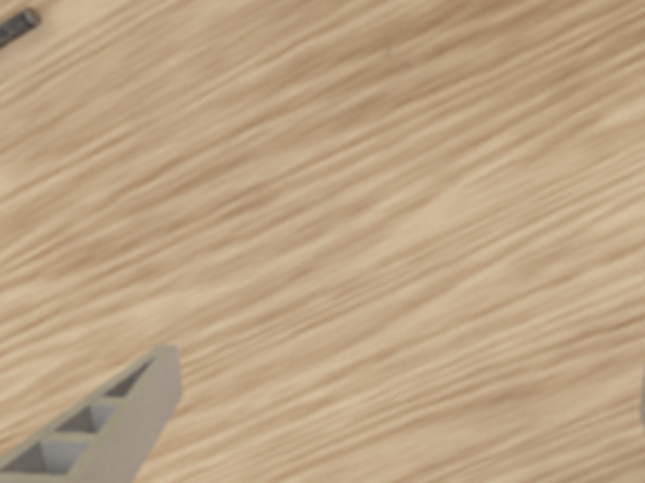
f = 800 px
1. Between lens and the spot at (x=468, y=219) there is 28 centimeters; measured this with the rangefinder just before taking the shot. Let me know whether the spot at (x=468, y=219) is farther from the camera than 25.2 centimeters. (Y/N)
Y
